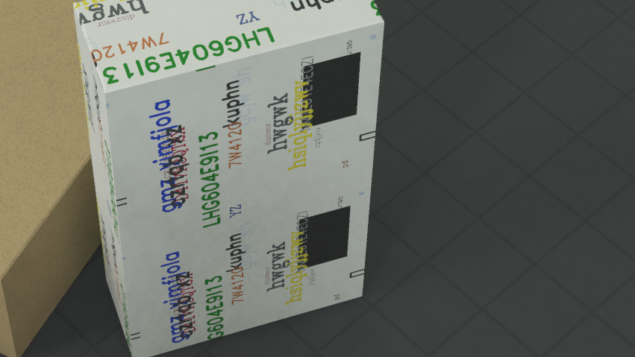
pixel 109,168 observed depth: 67 cm.
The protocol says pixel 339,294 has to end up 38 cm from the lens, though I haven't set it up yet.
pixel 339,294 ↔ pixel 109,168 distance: 15 cm.
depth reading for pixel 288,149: 69 cm.
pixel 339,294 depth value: 78 cm.
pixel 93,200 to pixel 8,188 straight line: 4 cm.
